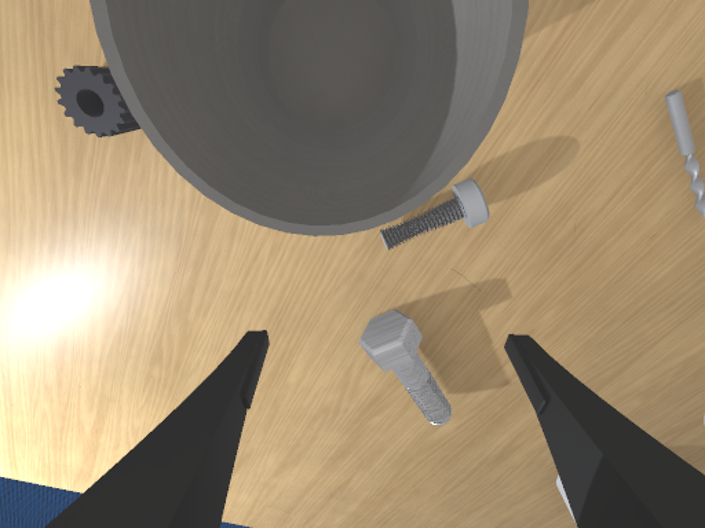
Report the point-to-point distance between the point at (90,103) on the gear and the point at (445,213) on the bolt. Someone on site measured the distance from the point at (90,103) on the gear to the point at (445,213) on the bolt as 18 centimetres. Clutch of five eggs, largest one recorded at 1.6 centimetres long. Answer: 18 centimetres.
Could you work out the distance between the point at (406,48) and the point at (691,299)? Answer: 26.3 centimetres.
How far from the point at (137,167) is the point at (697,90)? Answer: 29.6 centimetres.
